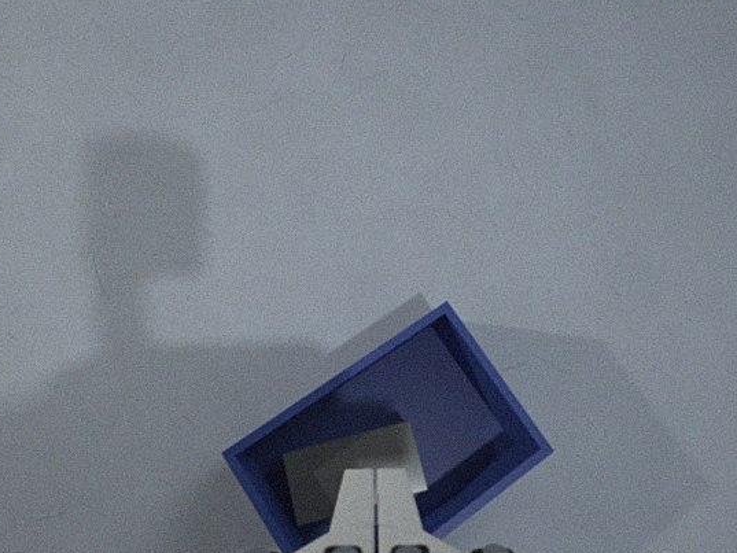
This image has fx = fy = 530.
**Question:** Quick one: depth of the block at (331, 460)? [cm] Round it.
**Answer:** Around 23 centimetres.

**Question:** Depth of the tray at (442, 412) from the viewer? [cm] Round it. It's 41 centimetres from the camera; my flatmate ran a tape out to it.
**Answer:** 41 centimetres.

